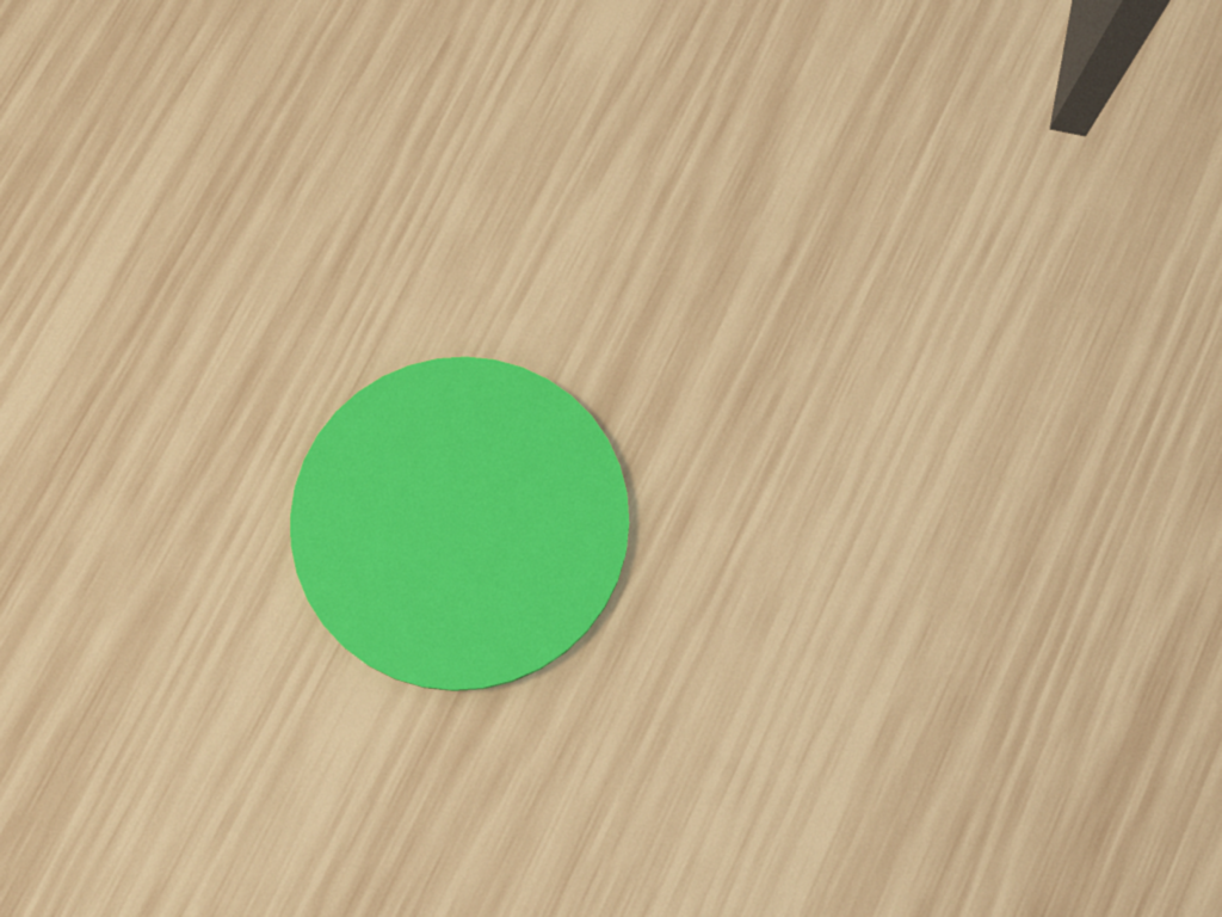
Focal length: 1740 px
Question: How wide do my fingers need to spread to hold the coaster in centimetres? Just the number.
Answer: 8.7

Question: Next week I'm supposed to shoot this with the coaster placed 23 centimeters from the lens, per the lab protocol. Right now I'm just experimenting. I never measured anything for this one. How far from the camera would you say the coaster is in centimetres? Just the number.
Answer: 44.8

